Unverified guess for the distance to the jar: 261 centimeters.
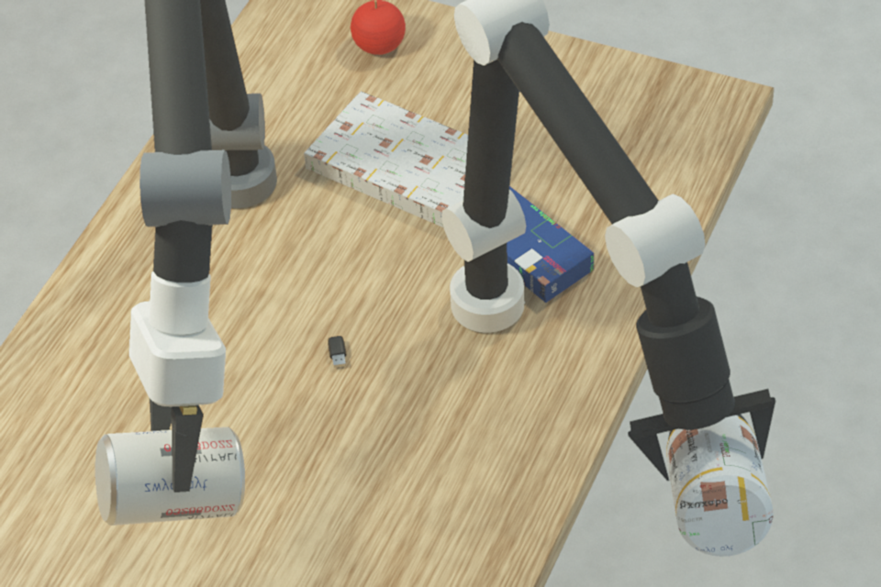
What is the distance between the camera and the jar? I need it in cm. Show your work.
Real size ≈ 11.2 cm
Edges: (704, 428), (734, 554)
Size in the image = √((734 - 704)² + (554 - 428)²) = 130 px
Focal length ≈ 2220 px
Depth = focal length × real size / size in the image = 2220 × 11.2 / 130 = 191.3 cm
